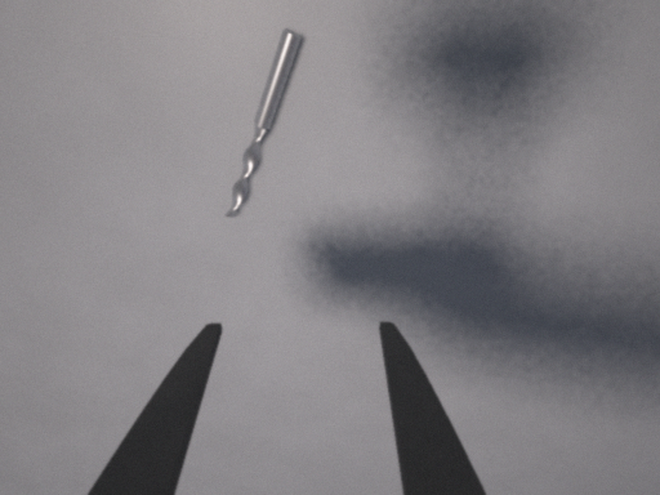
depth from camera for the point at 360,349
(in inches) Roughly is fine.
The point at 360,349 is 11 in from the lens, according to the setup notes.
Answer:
11
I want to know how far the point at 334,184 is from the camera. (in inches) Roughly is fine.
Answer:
8
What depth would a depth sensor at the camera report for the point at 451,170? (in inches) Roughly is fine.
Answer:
8
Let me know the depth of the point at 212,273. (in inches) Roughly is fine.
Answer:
10
